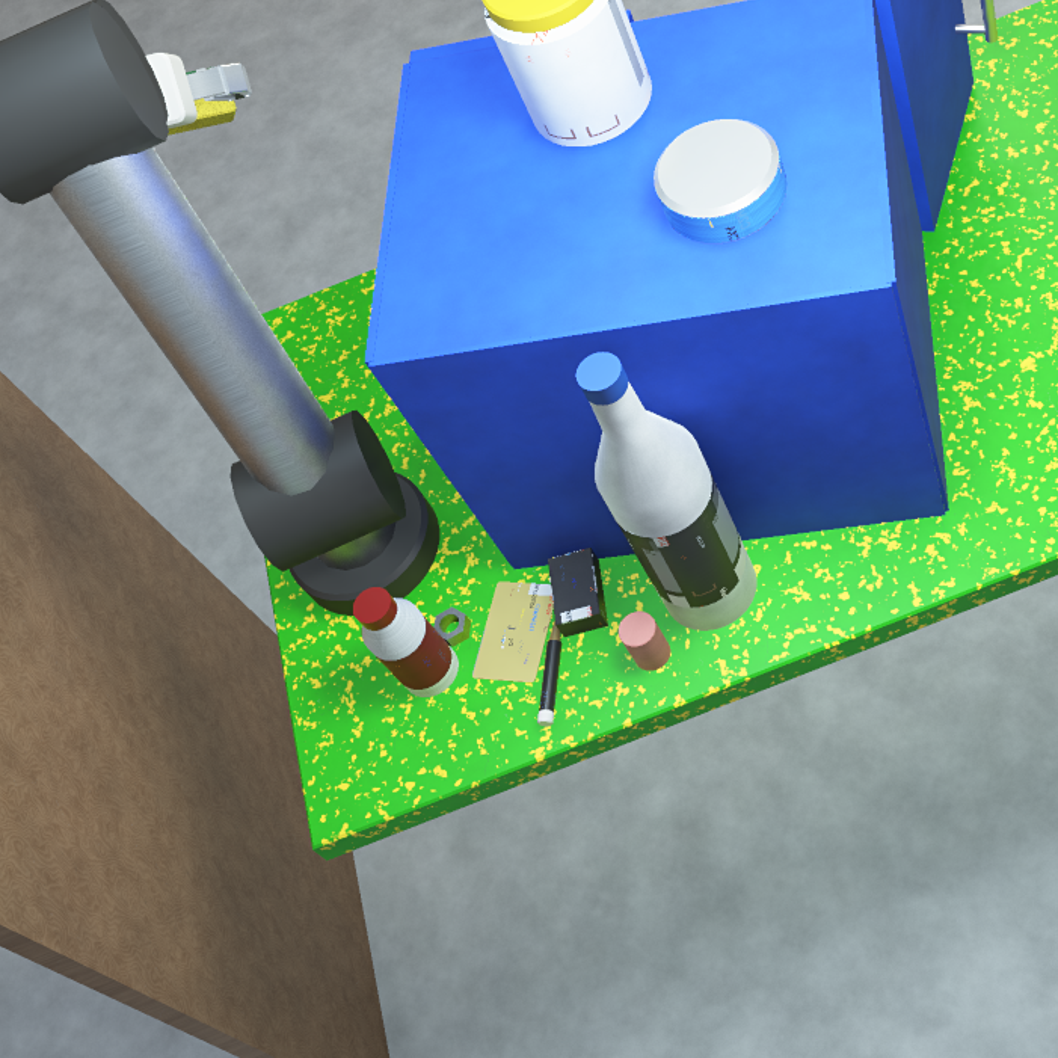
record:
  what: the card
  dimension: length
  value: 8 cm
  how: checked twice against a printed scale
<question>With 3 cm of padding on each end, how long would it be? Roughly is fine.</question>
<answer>14 cm</answer>
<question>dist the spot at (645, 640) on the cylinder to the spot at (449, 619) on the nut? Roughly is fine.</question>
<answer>18 cm</answer>
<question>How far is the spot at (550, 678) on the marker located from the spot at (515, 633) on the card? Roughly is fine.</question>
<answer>6 cm</answer>
